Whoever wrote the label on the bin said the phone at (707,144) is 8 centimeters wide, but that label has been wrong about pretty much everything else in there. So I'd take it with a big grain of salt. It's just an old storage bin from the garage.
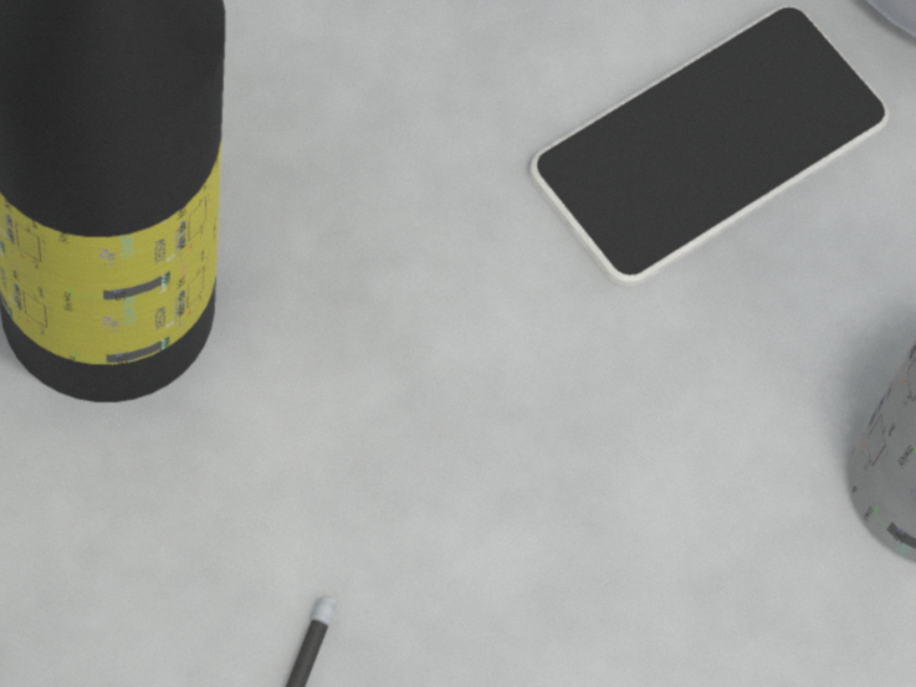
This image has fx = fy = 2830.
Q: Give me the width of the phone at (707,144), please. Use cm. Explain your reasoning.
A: Distance from the camera ≈ 118.0 cm
Opposite edges: (666, 74), (752, 212)
Size in pixels = √((752 - 666)² + (212 - 74)²) = 163 px
Actual size = distance from the camera · size in pixels / focal length = 118.0 · 163 / 2830 = 6.8 cm
